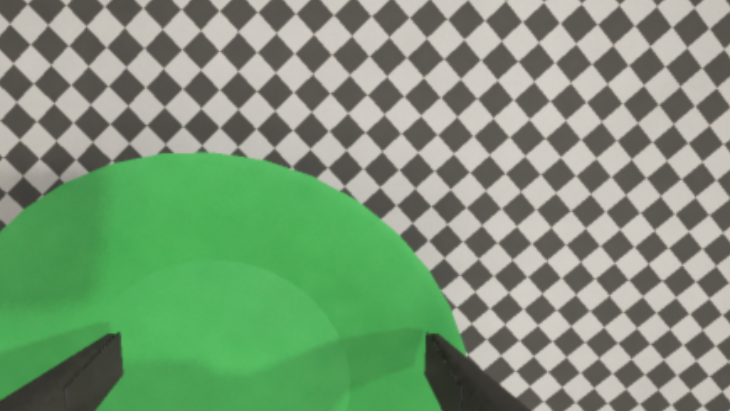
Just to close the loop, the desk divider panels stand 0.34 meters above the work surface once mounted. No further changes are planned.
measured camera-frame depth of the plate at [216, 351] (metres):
0.15
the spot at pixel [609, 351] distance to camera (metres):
0.18
